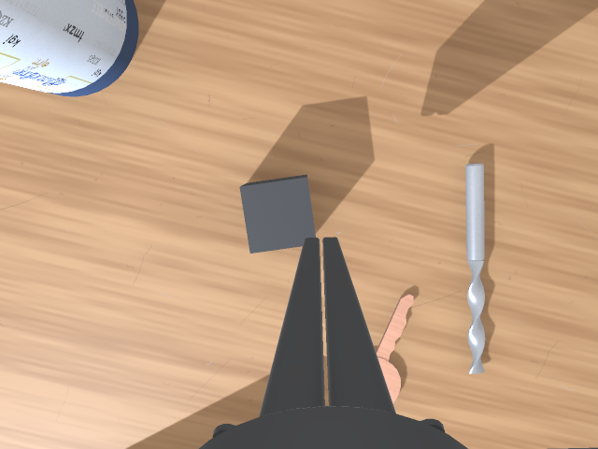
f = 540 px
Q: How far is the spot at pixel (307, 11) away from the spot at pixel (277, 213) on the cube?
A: 3.3 in
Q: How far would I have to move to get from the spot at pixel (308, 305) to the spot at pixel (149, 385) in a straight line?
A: 5.1 in
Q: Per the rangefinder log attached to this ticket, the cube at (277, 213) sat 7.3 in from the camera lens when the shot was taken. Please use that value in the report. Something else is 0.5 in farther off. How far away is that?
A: 7.8 in
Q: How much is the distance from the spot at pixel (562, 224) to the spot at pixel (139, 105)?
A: 6.6 in
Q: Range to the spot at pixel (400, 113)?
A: 8 in
